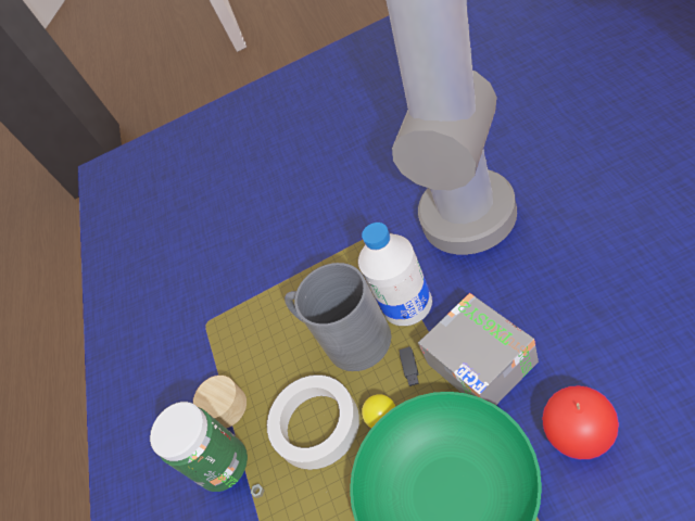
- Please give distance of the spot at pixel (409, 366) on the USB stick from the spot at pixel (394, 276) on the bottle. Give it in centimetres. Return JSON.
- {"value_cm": 11.7}
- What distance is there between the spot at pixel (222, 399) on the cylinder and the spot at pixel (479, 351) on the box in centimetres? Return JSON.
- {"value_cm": 32.6}
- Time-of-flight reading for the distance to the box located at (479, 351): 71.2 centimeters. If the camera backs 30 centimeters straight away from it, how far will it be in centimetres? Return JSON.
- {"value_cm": 101.2}
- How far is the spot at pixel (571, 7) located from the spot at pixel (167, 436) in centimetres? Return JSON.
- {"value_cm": 93.7}
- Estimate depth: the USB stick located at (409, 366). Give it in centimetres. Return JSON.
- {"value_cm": 78.2}
